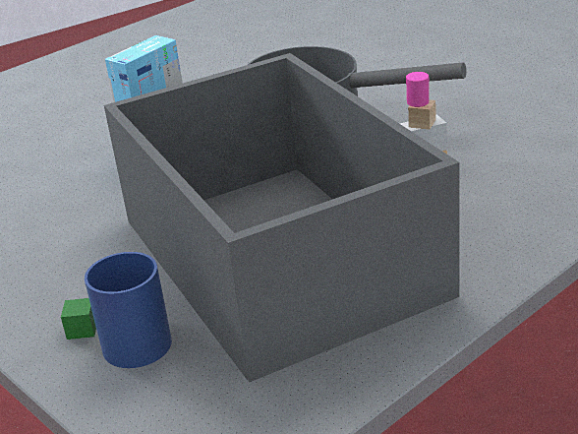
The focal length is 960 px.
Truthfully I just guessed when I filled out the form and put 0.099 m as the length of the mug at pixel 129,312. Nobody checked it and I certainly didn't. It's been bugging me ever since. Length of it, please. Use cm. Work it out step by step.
Depth: about 102.2 cm
Opposite edges: (116, 253), (139, 366)
Span in pixels = sqrt((139 - 116)^2 + (366 - 253)^2) = 115 px
Real span = depth * span in pixels / focal length = 102.2 * 115 / 960 = 12.2 cm
